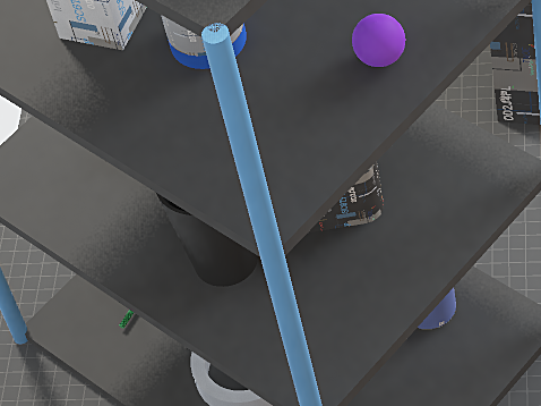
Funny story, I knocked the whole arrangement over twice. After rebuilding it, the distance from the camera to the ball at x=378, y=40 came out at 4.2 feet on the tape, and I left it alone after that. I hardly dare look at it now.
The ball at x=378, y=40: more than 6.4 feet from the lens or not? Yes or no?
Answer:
No
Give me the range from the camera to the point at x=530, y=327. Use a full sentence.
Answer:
The distance between the lens and the point at x=530, y=327 is 5.4 feet.
